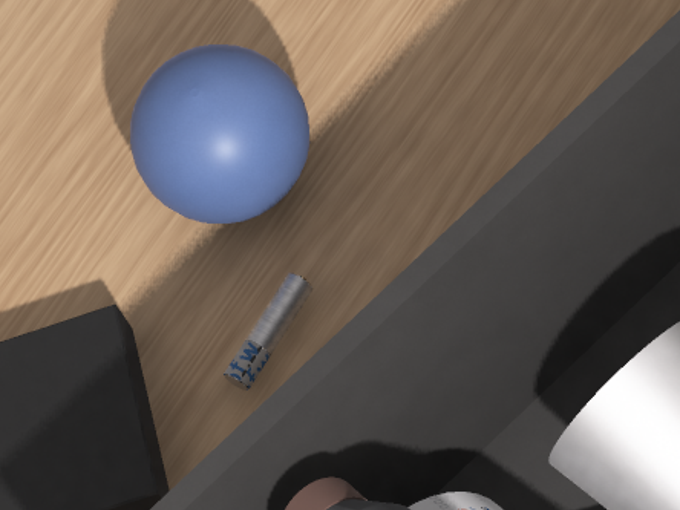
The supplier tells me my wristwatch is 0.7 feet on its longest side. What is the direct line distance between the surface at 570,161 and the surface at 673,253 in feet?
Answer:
Just about 0.3 feet.
